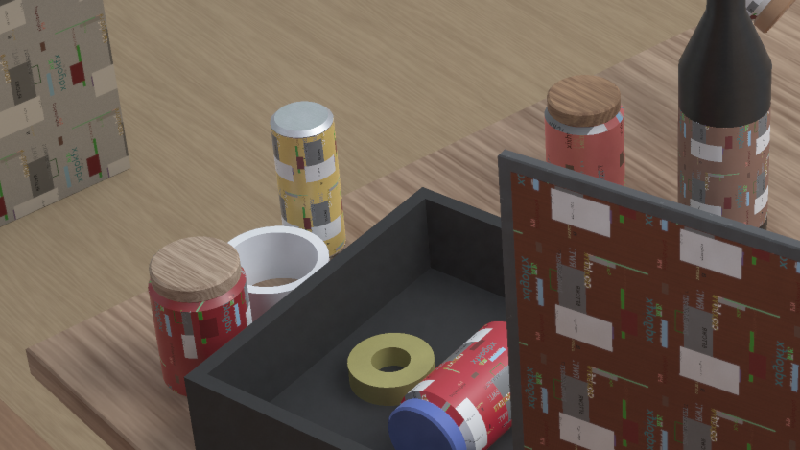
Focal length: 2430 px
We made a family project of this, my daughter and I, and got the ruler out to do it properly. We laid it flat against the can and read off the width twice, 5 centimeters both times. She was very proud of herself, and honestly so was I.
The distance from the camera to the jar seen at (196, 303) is 183 centimeters.
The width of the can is 5 centimeters.
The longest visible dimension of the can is 11 centimeters.
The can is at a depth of 197 centimeters.
